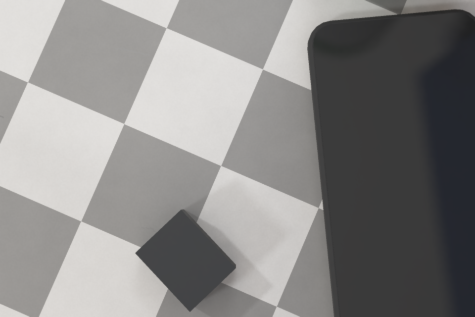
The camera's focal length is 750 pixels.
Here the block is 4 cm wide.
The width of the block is 4 cm.
